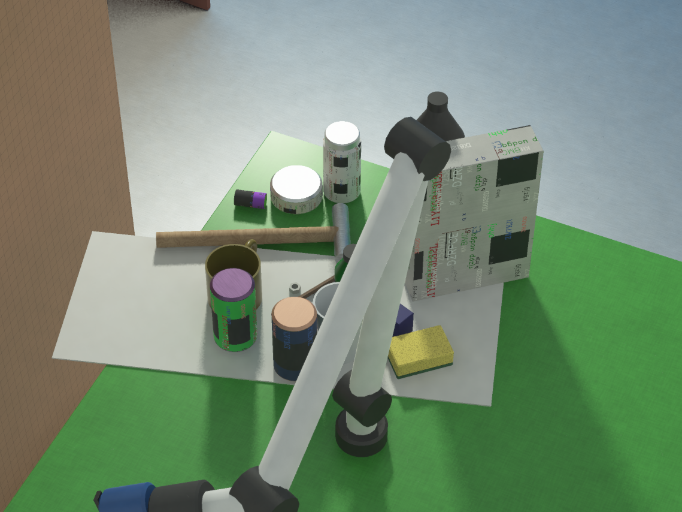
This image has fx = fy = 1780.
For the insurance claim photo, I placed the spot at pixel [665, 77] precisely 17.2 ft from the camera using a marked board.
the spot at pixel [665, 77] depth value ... 17.2 ft.
